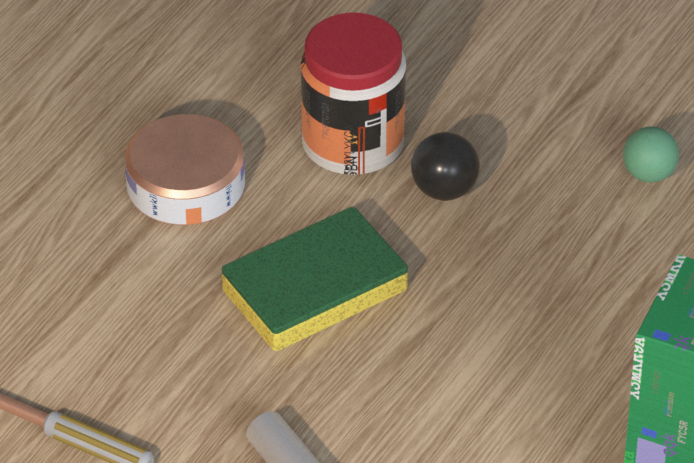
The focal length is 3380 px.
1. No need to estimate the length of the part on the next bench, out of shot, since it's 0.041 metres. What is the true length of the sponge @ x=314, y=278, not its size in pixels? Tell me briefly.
close to 0.11 metres
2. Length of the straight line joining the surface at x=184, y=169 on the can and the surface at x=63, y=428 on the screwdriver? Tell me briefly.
~0.24 metres
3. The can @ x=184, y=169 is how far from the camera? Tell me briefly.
Estimated at 2.39 metres.
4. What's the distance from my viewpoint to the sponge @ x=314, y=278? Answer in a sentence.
Its depth is about 2.33 metres.
